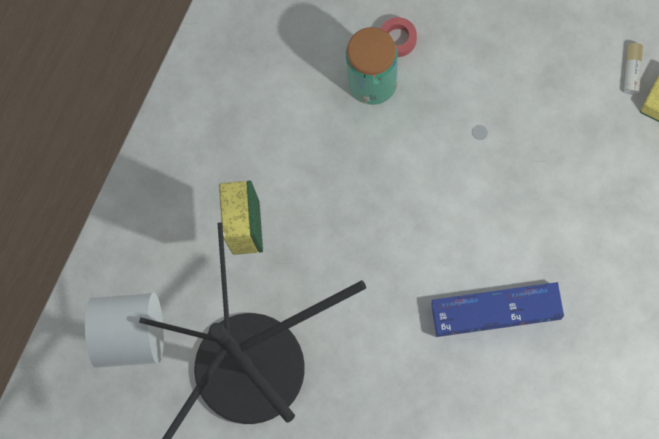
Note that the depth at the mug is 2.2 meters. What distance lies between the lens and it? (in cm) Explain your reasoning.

Distance = 220.0 cm (from the question)
No estimate is needed, so the answer is 220.0 cm.
